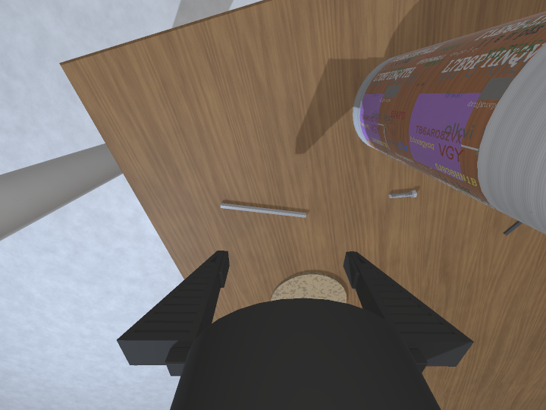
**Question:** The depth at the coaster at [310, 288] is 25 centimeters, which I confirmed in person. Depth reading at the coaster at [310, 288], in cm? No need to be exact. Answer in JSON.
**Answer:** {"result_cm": 25}

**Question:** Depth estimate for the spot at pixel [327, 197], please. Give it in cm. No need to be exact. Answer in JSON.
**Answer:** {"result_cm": 20}

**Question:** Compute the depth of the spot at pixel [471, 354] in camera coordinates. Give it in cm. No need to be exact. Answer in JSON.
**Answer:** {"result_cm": 33}

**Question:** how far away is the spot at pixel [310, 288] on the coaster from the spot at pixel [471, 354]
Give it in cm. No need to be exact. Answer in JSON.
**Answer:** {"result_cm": 29}

